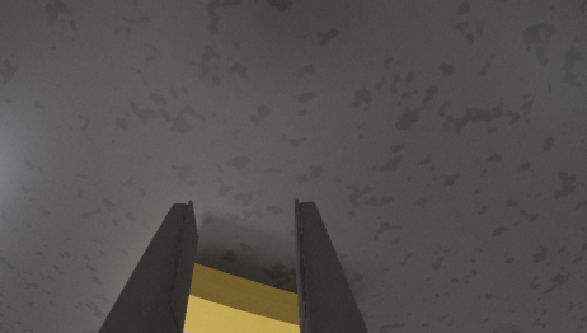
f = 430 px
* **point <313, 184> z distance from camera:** 7.8 in
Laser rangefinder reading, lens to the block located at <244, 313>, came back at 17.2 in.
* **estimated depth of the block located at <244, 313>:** 17.2 in
